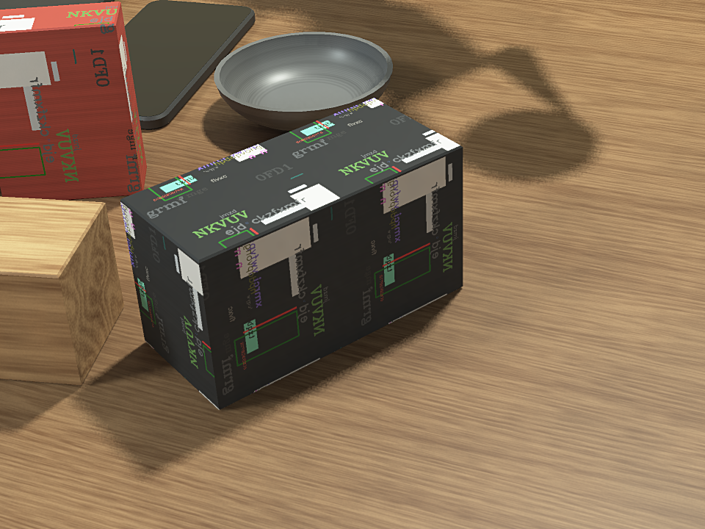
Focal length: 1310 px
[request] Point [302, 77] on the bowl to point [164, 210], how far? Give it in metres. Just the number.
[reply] 0.259
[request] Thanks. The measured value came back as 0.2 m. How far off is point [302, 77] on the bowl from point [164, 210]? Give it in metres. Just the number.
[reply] 0.2
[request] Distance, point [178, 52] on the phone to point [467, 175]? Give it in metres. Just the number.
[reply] 0.167
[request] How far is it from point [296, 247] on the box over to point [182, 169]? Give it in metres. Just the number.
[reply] 0.148
